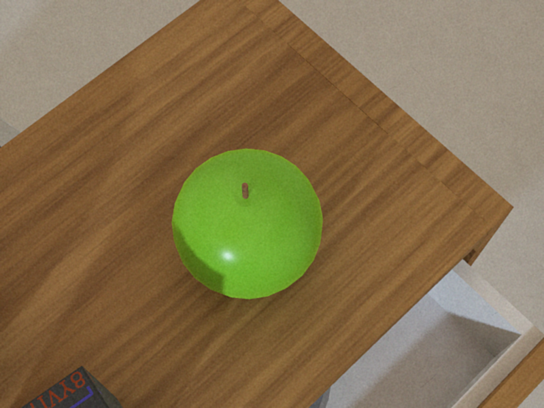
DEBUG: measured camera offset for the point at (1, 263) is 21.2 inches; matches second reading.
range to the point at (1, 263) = 21.2 inches
